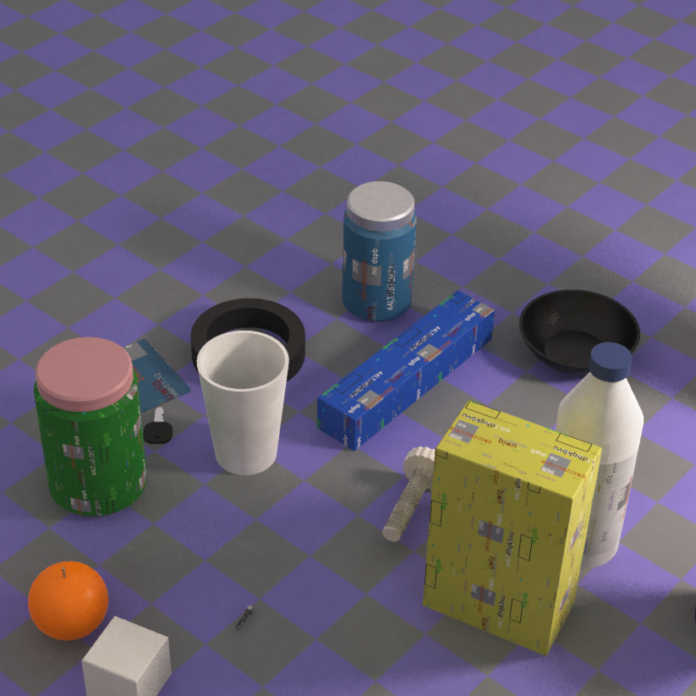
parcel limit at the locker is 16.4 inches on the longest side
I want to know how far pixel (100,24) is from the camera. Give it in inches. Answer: ~73.9 inches.
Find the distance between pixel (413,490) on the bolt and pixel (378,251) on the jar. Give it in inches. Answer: ~9.8 inches.
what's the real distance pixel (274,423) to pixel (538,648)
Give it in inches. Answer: ~11.2 inches.
